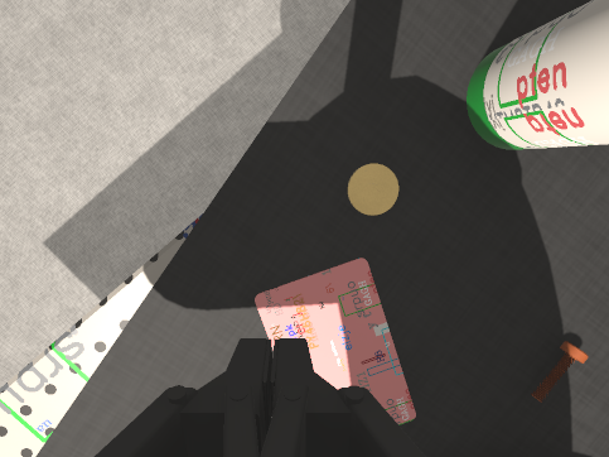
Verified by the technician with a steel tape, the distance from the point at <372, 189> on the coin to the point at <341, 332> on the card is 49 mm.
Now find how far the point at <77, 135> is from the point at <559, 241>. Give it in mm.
680 mm

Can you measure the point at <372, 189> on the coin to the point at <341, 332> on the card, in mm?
I get 49 mm.

